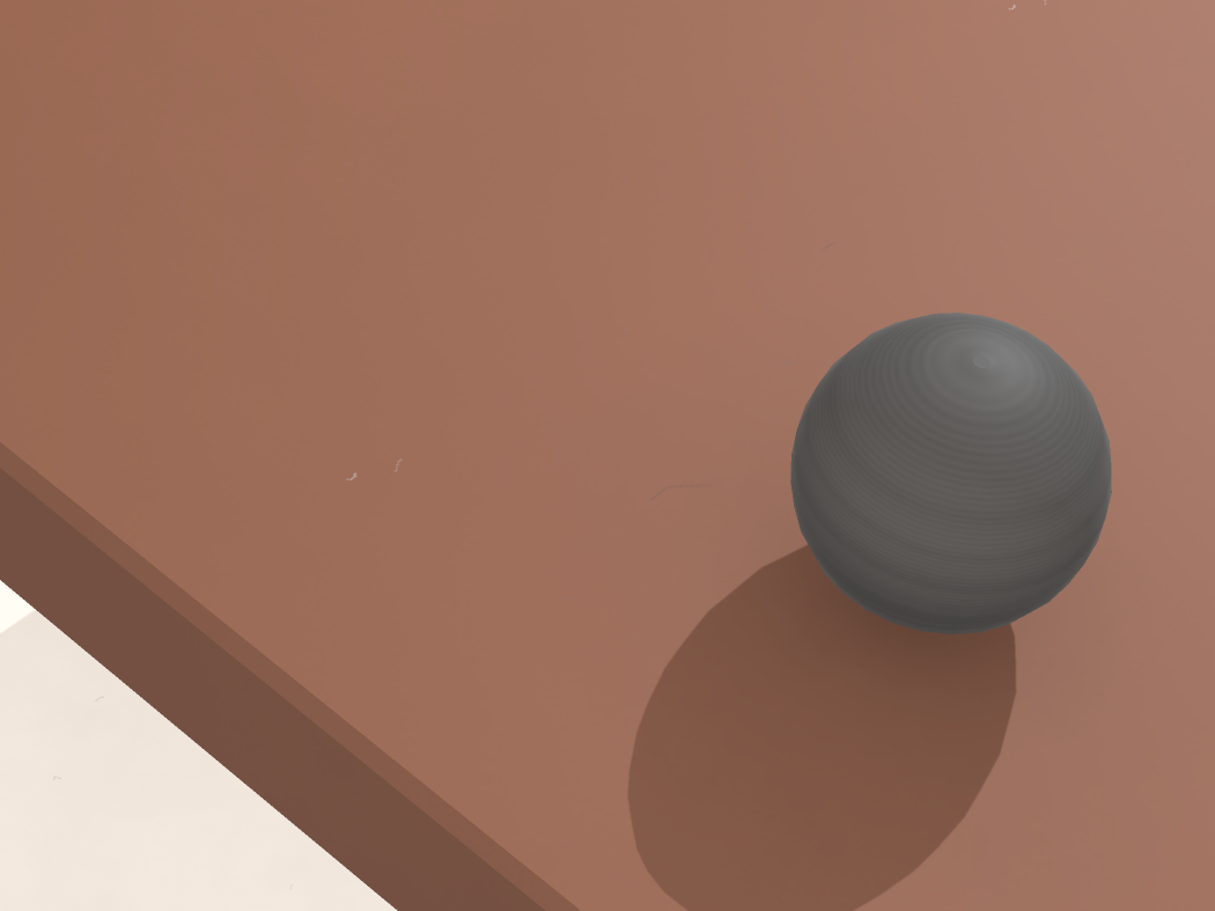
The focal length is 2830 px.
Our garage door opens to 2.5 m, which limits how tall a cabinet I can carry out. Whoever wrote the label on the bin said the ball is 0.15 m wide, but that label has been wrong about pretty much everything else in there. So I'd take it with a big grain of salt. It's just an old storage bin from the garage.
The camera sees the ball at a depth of 0.357 m.
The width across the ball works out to 0.042 m.
